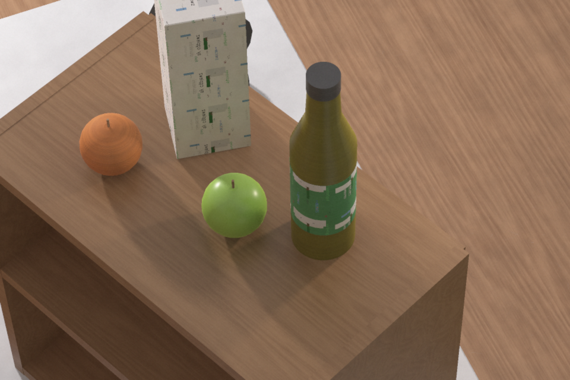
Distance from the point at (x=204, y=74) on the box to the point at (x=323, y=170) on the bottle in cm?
approx. 17cm
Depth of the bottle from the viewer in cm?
approx. 176cm
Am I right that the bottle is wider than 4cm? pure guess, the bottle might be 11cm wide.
yes
